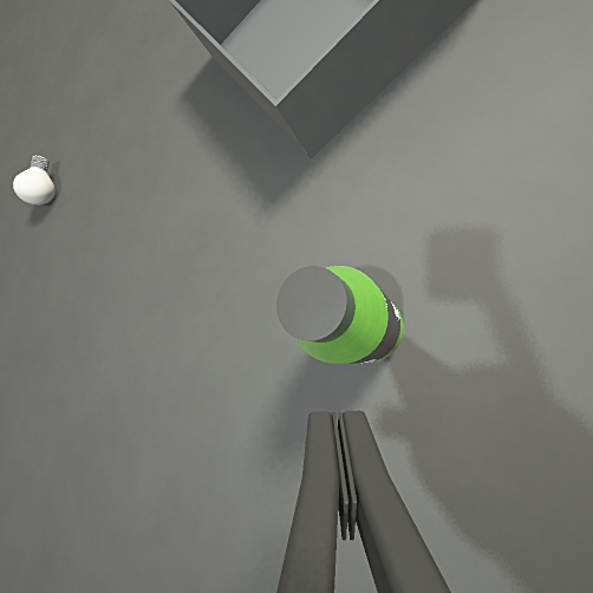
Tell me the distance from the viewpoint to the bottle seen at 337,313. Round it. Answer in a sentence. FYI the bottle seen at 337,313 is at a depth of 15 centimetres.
The distance from the camera to the bottle seen at 337,313 is 15 centimetres.
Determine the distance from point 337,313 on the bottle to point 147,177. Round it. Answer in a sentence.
Going straight from point 337,313 on the bottle to point 147,177 covers 38 centimetres.
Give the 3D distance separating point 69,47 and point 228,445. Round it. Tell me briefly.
The distance from point 69,47 to point 228,445 is 74 centimetres.
